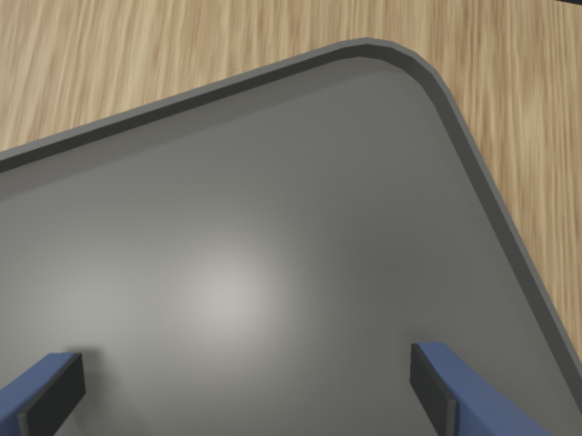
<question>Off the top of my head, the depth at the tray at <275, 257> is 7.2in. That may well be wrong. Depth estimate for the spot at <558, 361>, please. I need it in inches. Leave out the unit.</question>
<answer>6.2</answer>
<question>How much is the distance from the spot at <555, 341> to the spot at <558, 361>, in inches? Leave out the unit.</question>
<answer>0.3</answer>
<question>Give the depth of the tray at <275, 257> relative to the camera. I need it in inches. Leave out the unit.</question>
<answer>5.9</answer>
